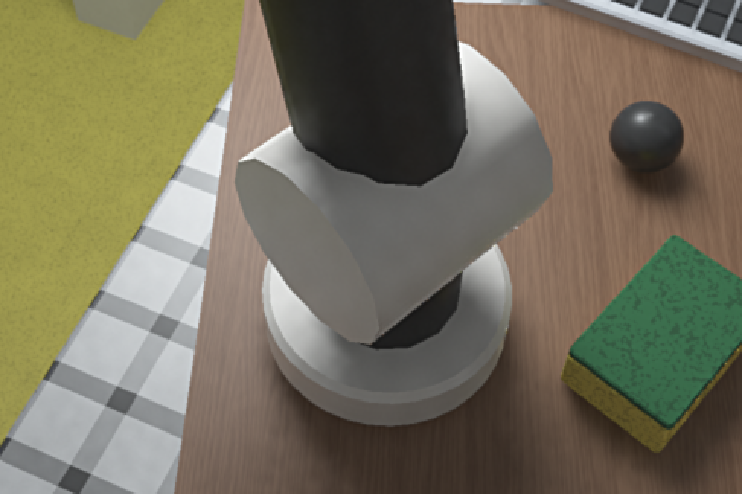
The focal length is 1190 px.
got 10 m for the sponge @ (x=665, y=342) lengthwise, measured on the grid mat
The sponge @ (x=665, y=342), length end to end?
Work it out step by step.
10 m can't be right, so I'll go by the picture.
Depth ≈ 62.0 cm
Opposite edges: (604, 412), (722, 267)
Size in pixels = √((722 − 604)² + (412 − 267)²) = 187 px
Real size = depth × size in pixels ÷ focal length = 62.0 × 187 ÷ 1190 = 9.7 cm
